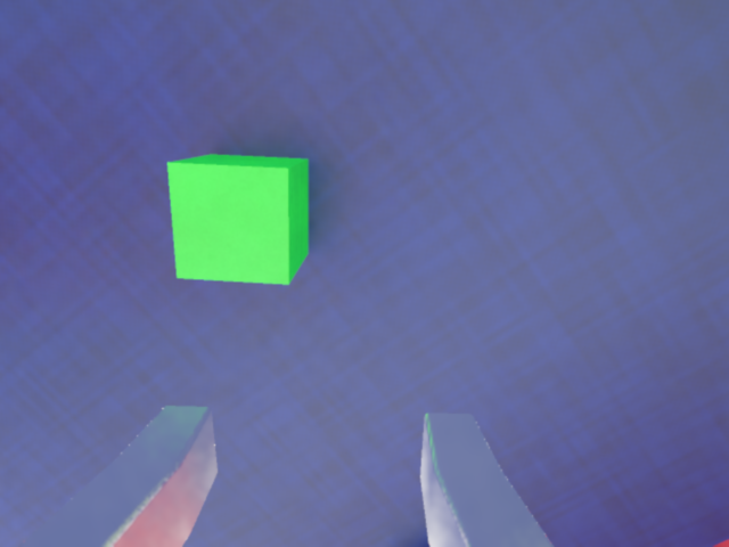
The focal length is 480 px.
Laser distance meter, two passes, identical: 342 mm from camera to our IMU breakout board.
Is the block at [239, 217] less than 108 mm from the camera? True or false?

false

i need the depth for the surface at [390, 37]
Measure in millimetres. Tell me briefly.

177 mm, roughly.

